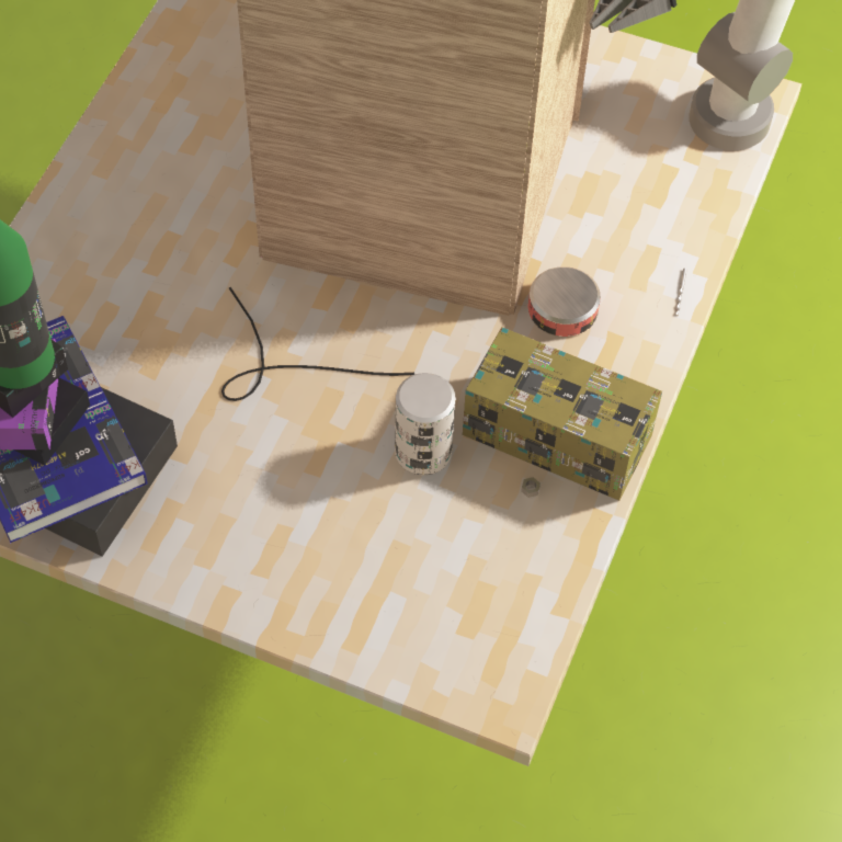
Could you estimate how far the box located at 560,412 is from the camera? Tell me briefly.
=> Approximately 6.8 feet.
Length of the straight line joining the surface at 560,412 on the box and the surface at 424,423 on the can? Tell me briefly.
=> 0.5 feet or so.
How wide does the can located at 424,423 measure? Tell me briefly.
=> 0.2 feet or so.
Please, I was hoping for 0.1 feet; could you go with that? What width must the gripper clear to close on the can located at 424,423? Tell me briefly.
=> Just about 0.2 feet.
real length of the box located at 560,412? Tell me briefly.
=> Roughly 0.7 feet.
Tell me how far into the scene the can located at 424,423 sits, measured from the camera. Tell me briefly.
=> Estimated at 6.7 feet.
